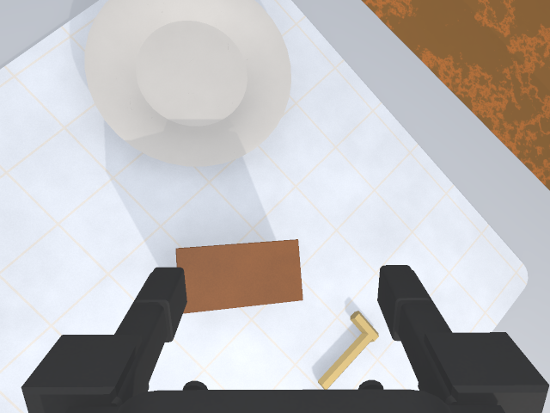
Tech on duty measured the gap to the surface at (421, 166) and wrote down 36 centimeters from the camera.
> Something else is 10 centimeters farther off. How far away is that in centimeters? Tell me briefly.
Going by the figure you gave, it's 46 centimeters.
